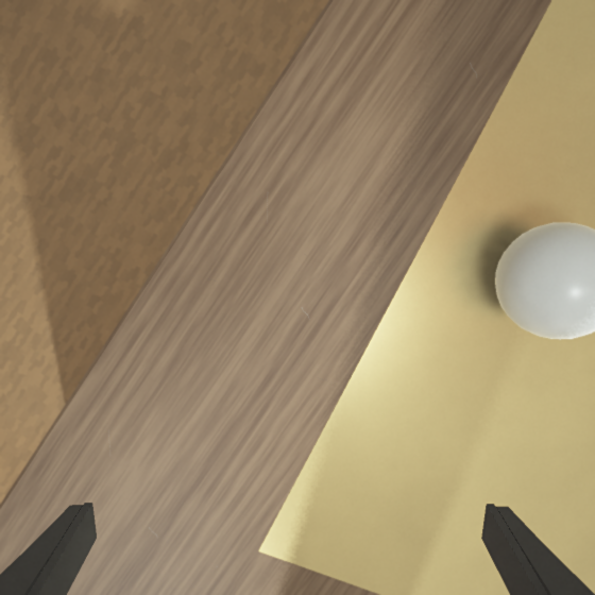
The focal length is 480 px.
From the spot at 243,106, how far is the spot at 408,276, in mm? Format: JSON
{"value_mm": 862}
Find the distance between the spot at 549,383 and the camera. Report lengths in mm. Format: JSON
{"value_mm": 324}
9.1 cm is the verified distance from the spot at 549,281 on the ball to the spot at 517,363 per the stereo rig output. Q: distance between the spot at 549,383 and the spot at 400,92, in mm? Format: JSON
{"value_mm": 215}
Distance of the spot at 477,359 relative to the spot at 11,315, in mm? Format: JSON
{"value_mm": 1063}
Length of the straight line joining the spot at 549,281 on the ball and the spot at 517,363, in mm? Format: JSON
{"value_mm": 91}
